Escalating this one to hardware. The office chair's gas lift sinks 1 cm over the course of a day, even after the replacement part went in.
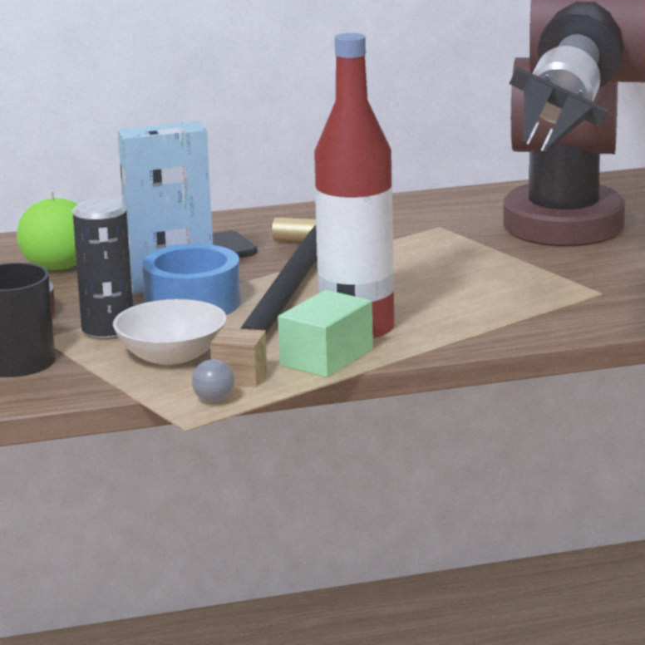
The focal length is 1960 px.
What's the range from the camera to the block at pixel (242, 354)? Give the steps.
Actual size ≈ 5.3 cm
Edges: (211, 355), (266, 359)
Size in pixels = √((266 - 211)² + (359 - 355)²) = 55 px
Distance = focal length · actual size / size in pixels = 1960 · 5.3 / 55 = 188.9 cm
